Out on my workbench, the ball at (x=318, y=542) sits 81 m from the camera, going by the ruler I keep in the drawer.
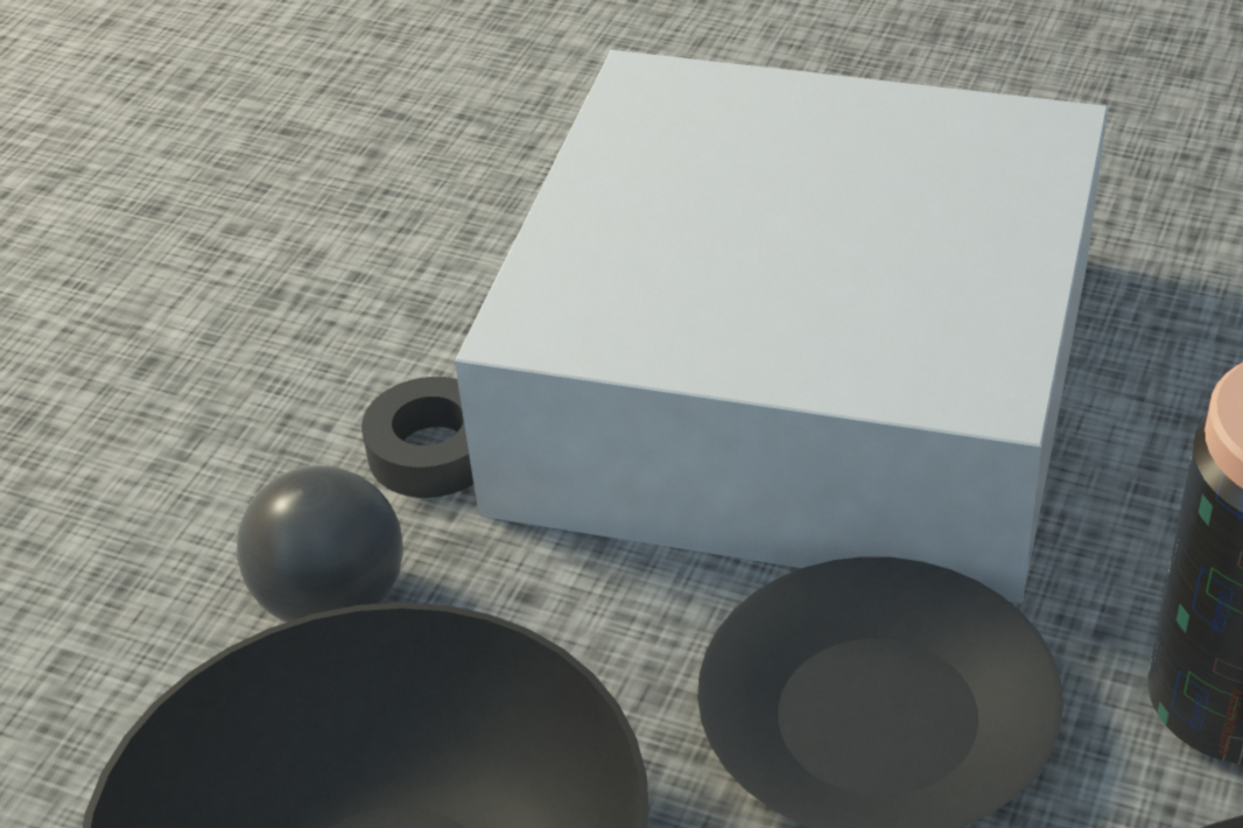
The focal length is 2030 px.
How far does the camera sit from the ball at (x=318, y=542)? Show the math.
81 m can't be right, so I'll go by the picture.
Actual size ≈ 6.4 cm
Opposite edges: (237, 555), (398, 524)
Size in the image = √((398 - 237)² + (555 - 524)²) = 164 px
Distance = focal length · actual size / size in the image = 2030 · 6.4 / 164 = 79.2 cm
